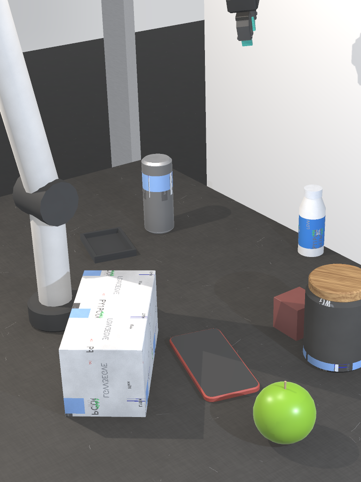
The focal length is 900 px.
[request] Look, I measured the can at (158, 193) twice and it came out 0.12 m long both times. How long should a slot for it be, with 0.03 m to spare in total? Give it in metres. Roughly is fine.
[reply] 0.15 m
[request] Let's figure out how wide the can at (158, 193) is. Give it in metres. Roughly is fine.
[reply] 0.04 m
